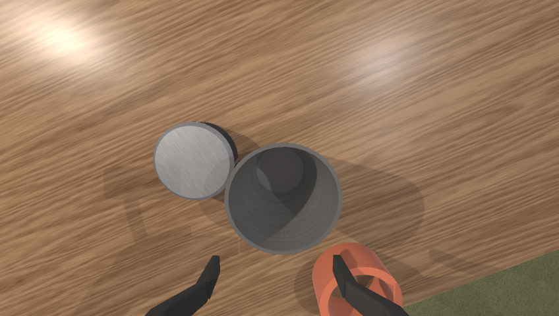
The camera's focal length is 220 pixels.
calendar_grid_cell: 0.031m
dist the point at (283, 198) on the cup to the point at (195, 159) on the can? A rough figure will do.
0.11m.
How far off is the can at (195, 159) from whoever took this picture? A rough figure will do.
0.23m.
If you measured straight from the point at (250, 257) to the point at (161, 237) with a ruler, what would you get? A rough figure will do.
0.12m.
